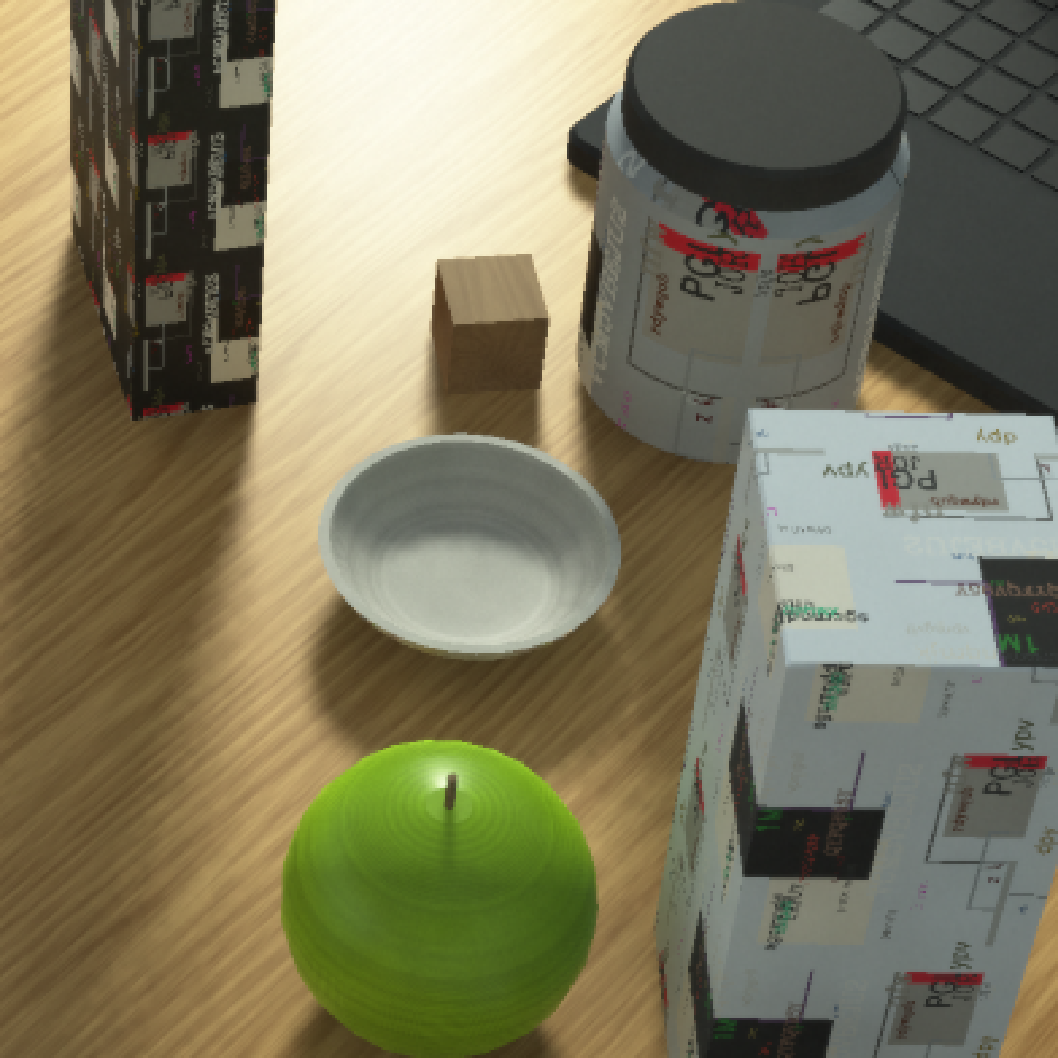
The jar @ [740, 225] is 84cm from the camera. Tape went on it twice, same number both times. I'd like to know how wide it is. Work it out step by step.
Depth: about 84.0 cm (your figure)
Opposite edges: (598, 203), (887, 261)
Apparent size = sqrt((887 - 598)^2 + (261 - 203)^2) = 295 px
Focal length: about 3510 px
Actual size = depth * apparent size / focal length = 84.0 * 295 / 3510 = 7.1 cm
